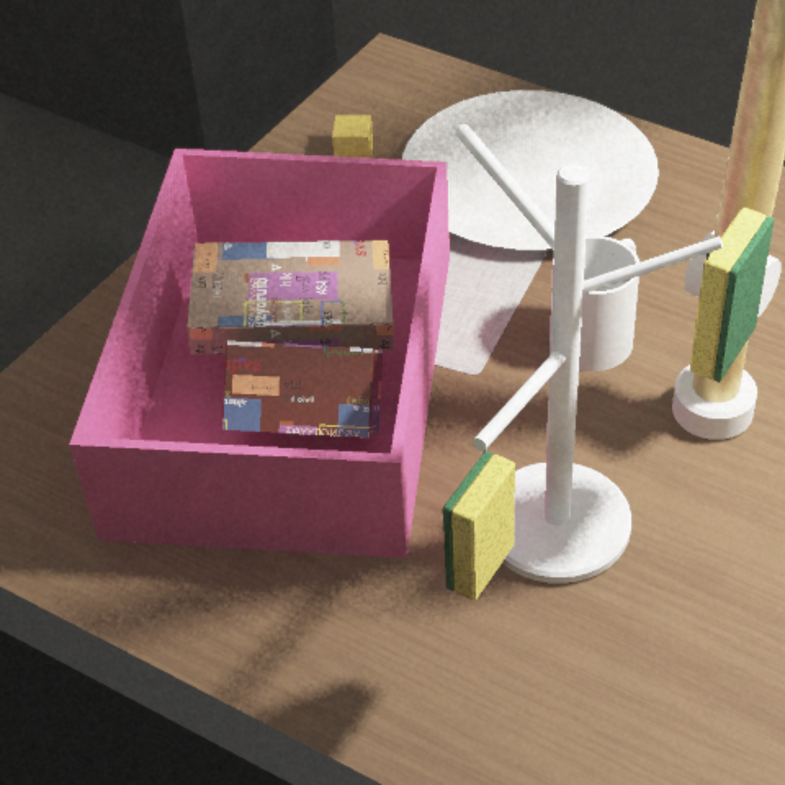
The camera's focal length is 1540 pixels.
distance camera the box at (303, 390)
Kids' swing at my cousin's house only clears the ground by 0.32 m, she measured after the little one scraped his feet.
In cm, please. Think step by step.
Real size ≈ 13.2 cm
Opposite edges: (224, 385), (379, 393)
Apparent size = √((379 - 224)² + (393 - 385)²) = 155 px
Depth = focal length · real size / apparent size = 1540 · 13.2 / 155 = 131.1 cm
